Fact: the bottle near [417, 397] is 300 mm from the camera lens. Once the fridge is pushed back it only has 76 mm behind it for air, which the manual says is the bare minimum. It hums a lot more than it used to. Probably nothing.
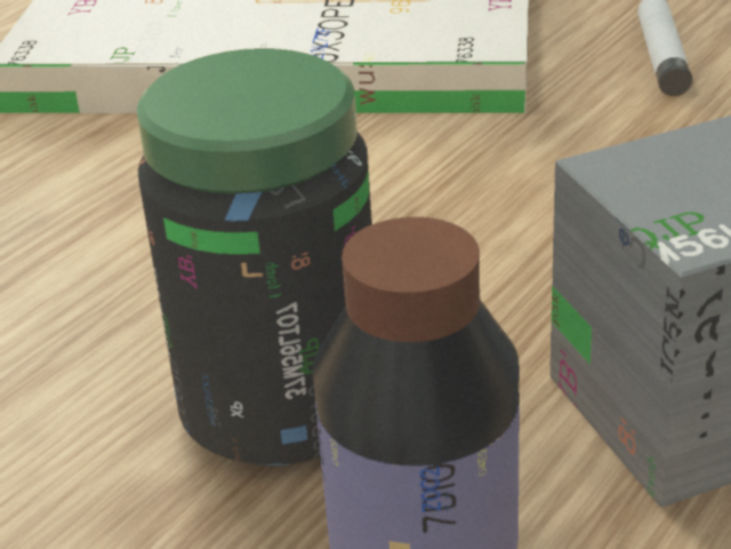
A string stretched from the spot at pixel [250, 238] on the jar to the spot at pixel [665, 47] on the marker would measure 295 mm.
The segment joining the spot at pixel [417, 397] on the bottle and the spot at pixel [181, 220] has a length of 87 mm.
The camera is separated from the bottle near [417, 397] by 300 mm.
